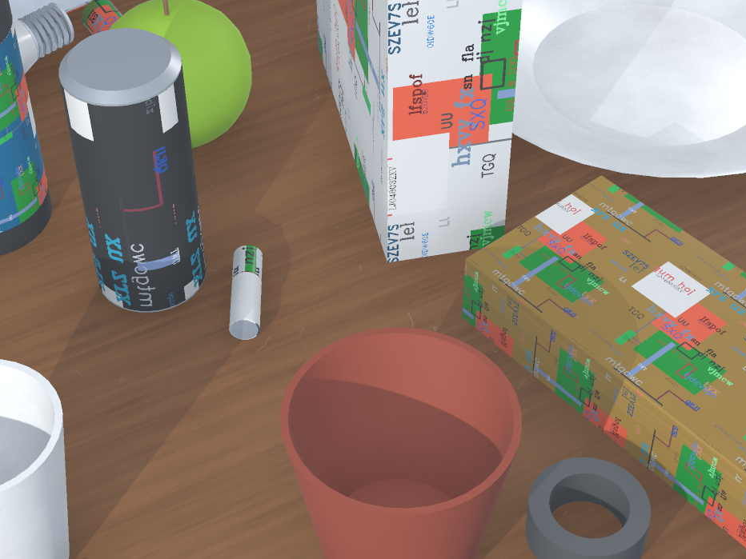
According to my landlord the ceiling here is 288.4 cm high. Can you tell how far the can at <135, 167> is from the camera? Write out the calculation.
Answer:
True span ~ 5.1 cm
Endpoints: (78, 177), (193, 163)
Span in the image = sqrt((193 - 78)**2 + (177 - 163)**2) = 116 px
Focal length ~ 1460 px
Depth = focal length * true span / span in the image = 1460 * 5.1 / 116 = 64.2 cm
